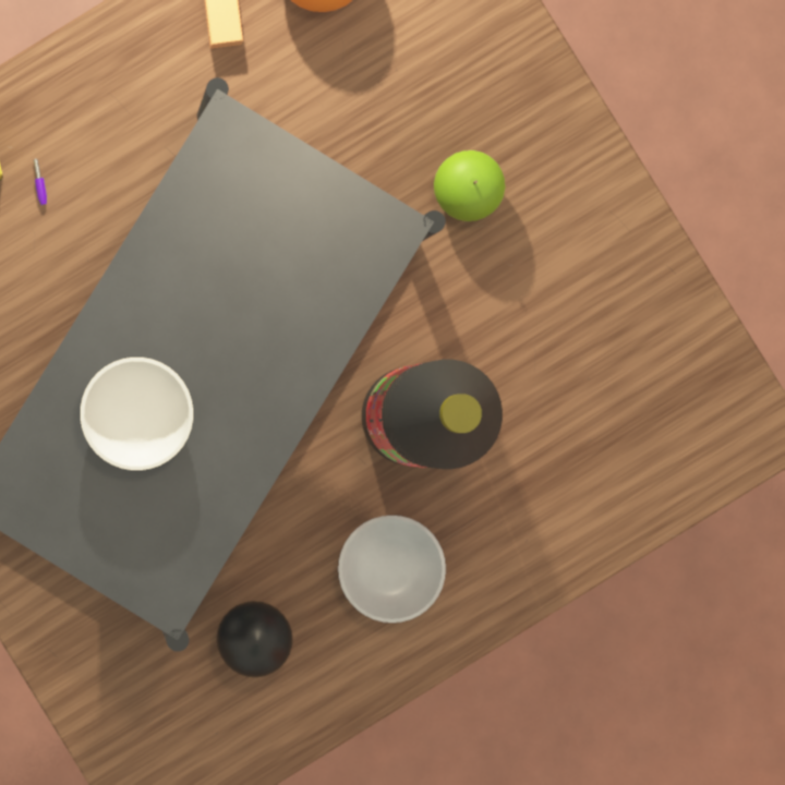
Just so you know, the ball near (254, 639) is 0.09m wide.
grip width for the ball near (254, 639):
0.09m
